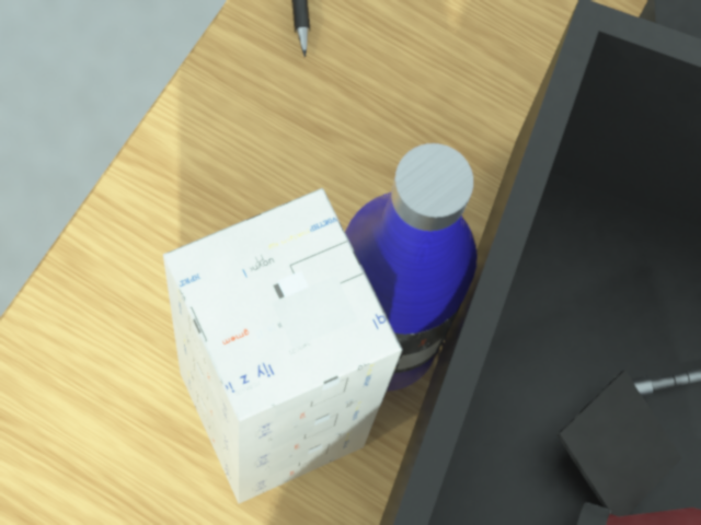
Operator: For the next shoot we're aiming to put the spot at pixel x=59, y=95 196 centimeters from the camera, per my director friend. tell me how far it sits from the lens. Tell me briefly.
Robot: Close to 178.9 centimeters.
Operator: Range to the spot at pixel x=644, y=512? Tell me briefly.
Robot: 80.7 centimeters from the camera.
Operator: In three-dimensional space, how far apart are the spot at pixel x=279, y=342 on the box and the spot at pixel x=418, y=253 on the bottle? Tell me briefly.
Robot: Straight line: 7.2 centimeters.
